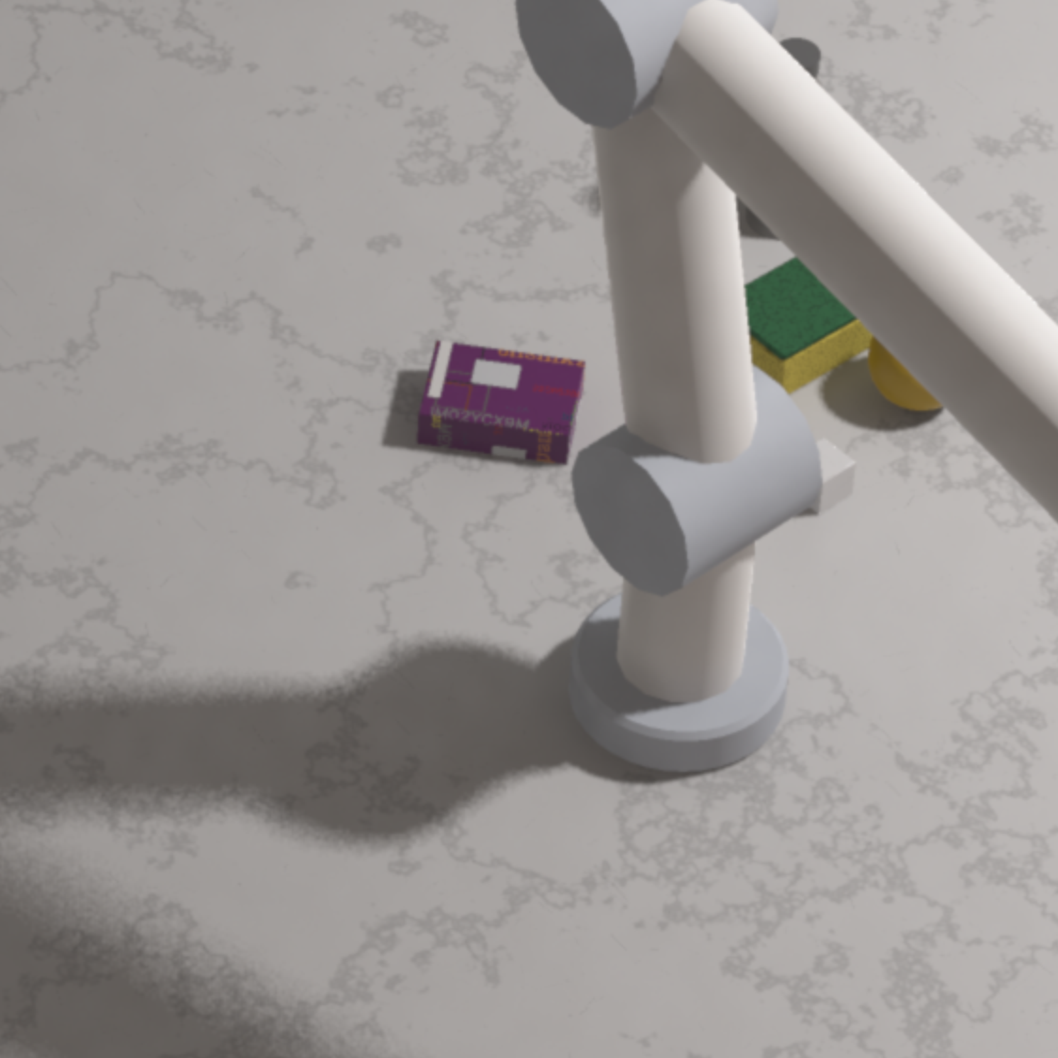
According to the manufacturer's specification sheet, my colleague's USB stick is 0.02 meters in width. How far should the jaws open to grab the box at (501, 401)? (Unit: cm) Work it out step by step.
Distance from the camera ≈ 438.6 cm
Endpoints: (423, 391), (576, 413)
Size in pixels = √((576 - 423)² + (413 - 391)²) = 155 px
Focal length ≈ 7000 px
Actual size = distance from the camera × size in pixels / focal length = 438.6 × 155 / 7000 = 9.7 cm
